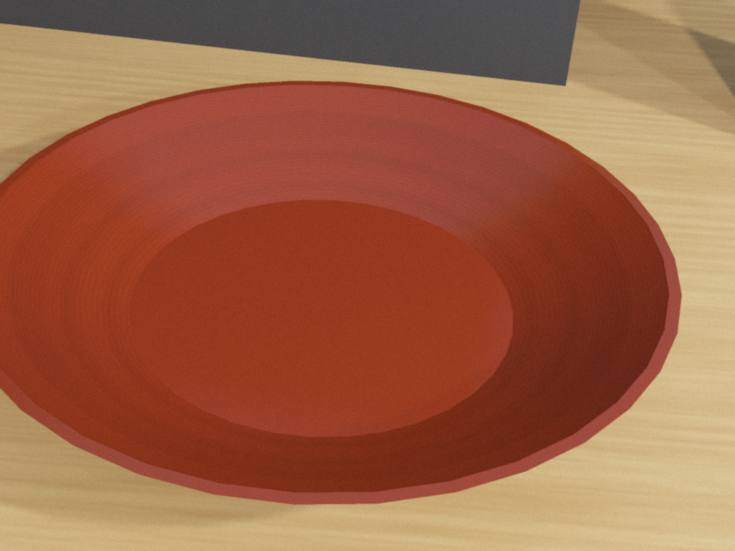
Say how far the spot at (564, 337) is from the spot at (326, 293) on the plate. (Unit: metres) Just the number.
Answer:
0.064
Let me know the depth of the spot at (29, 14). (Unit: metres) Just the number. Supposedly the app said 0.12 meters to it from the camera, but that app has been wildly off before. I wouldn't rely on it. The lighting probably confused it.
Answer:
0.422
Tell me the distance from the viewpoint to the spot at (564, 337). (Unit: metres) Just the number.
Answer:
0.27
